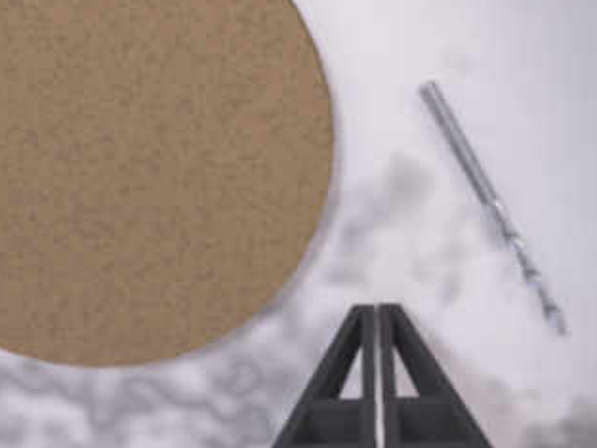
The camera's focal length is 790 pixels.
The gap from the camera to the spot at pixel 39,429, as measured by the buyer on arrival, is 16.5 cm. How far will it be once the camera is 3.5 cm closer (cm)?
13 cm
